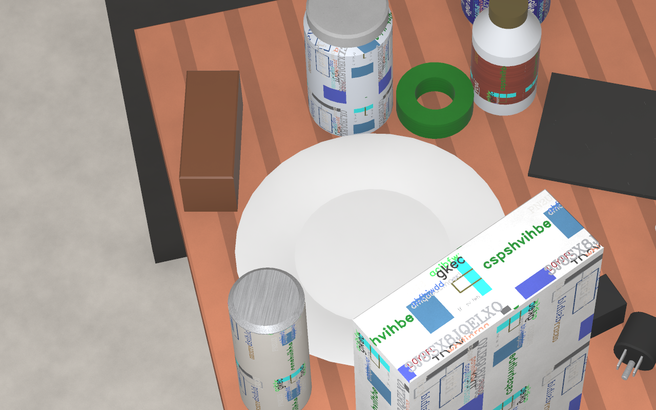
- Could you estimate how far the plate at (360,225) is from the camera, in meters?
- 1.61 m
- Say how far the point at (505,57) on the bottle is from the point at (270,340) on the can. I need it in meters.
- 0.33 m
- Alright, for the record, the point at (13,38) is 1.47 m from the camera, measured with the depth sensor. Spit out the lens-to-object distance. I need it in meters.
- 1.47 m
